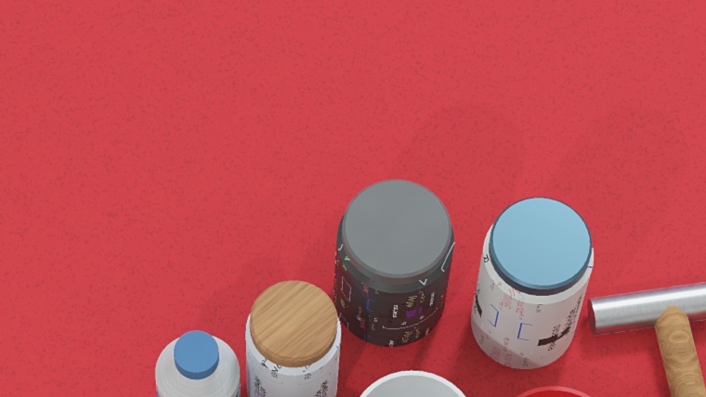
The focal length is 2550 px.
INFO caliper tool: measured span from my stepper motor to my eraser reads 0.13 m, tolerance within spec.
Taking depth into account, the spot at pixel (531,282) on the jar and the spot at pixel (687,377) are 0.17 m apart.
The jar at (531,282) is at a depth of 1.69 m.
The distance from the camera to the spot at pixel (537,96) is 1.91 m.
